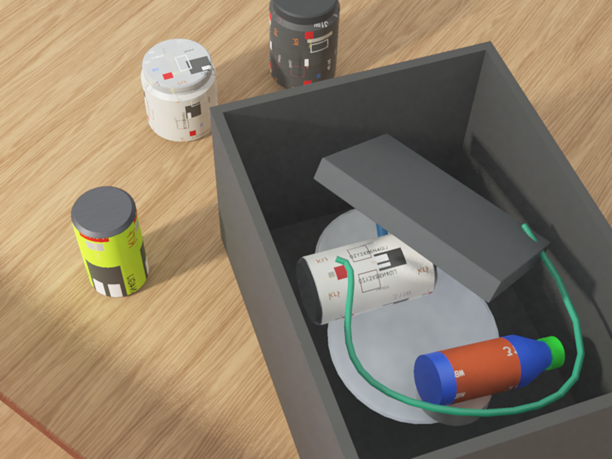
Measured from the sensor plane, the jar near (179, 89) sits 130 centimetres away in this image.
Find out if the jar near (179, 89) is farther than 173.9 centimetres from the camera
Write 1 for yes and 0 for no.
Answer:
0
